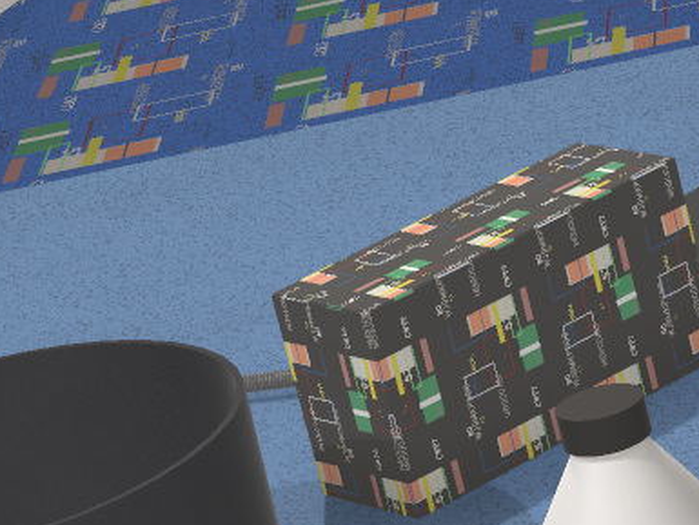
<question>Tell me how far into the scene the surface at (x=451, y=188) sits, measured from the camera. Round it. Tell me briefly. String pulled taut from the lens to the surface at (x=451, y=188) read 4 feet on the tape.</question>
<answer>The distance from the camera to the surface at (x=451, y=188) is 4 feet.</answer>
